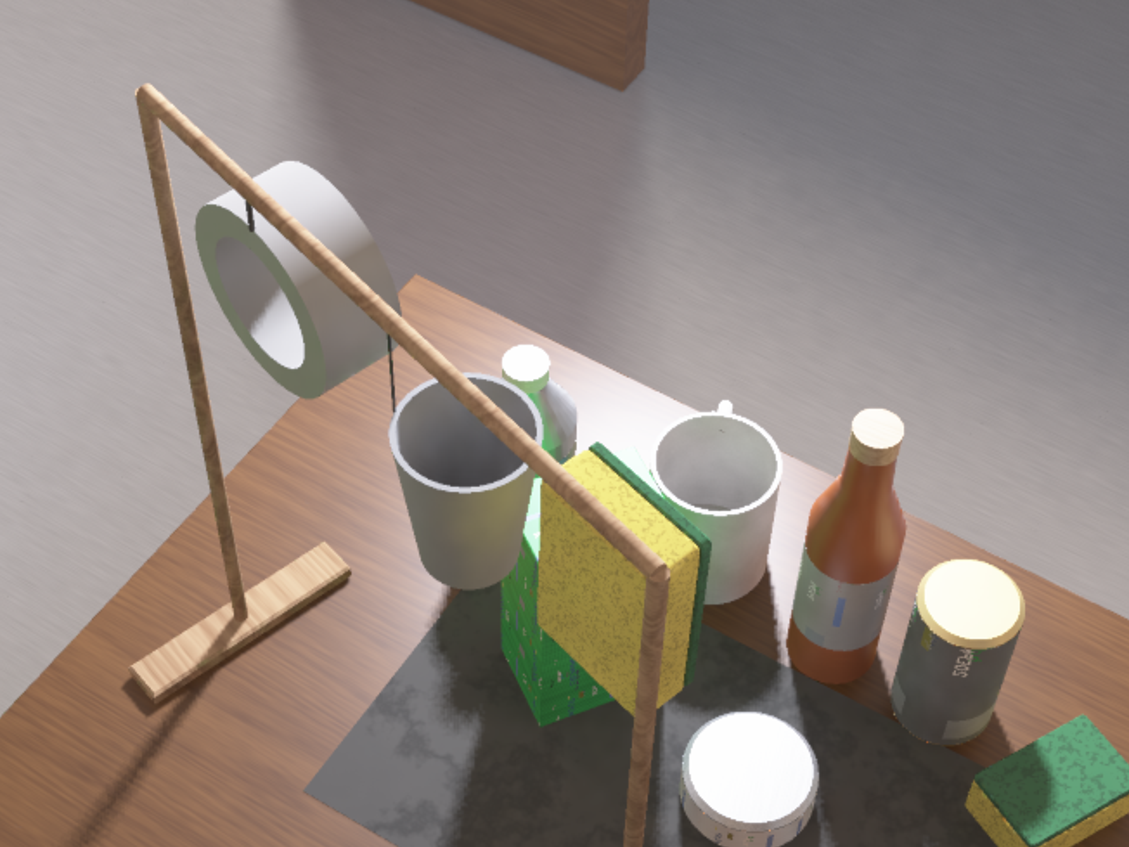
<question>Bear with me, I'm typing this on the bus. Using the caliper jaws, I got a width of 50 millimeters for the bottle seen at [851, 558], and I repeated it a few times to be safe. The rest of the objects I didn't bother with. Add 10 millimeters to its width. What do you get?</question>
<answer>60 millimeters</answer>
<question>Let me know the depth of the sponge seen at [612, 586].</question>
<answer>Roughly 743 millimeters</answer>
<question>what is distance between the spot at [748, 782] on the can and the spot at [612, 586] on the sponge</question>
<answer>Roughly 372 millimeters</answer>
